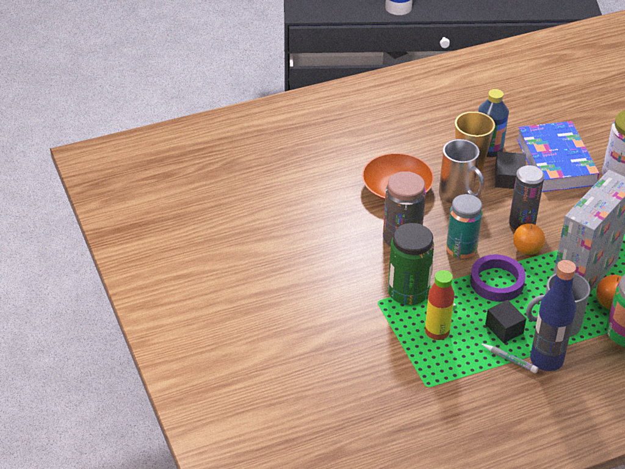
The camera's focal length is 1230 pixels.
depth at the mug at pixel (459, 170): 243 centimetres
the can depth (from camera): 236 centimetres
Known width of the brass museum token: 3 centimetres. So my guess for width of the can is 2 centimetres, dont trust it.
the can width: 5 centimetres
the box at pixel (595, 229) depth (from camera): 215 centimetres
